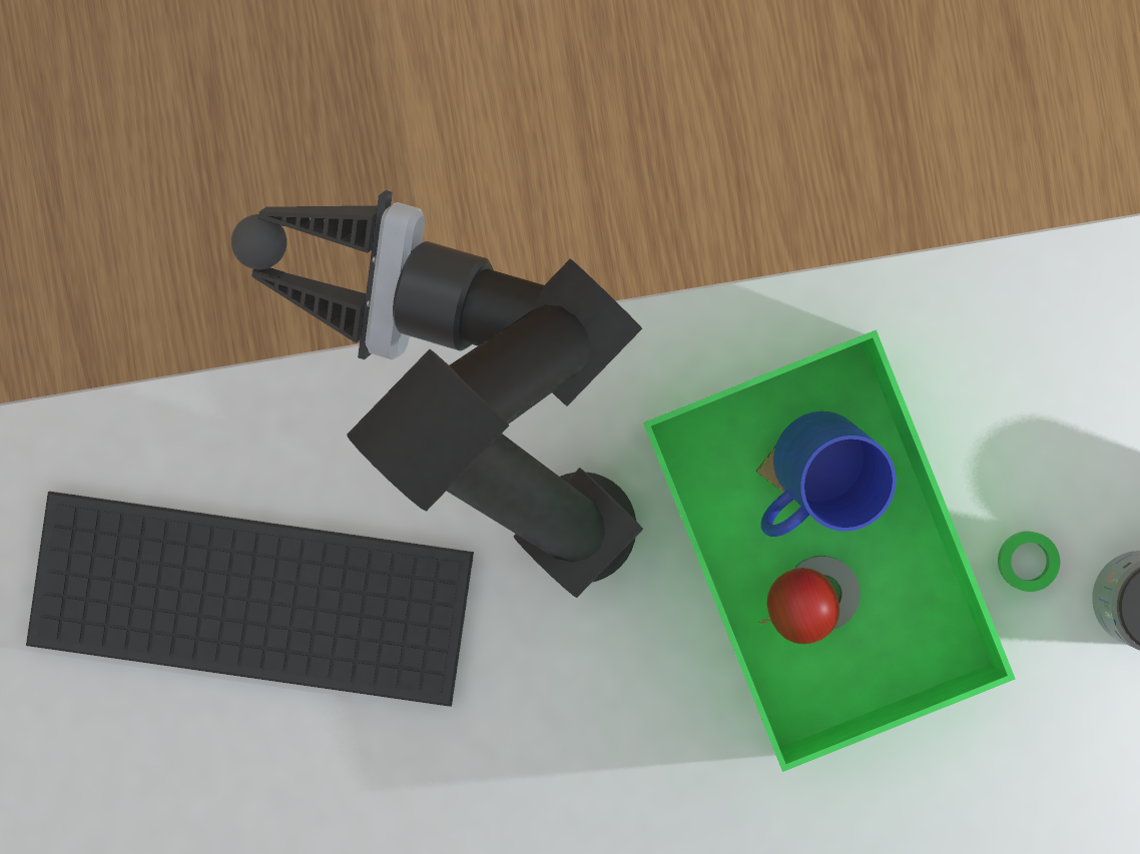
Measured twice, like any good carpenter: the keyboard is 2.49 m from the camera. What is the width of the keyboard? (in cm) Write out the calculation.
Distance: about 249.0 cm (as stated)
Edge pixels: (238, 676), (260, 521)
Apparent size = sqrt((260 - 238)^2 + (676 - 521)^2) = 157 px
Focal length: about 2990 px
True size = distance * apparent size / focal length = 249.0 * 157 / 2990 = 13.1 cm
